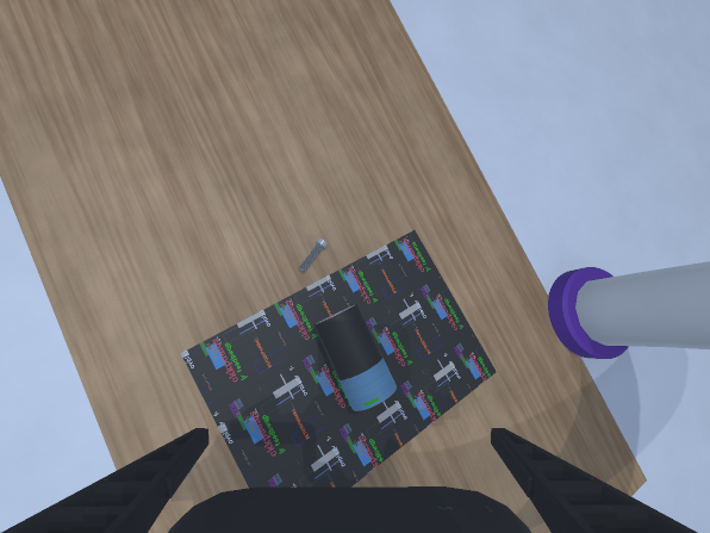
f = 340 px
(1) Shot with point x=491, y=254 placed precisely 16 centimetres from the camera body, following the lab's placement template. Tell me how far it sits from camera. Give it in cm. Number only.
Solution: 16
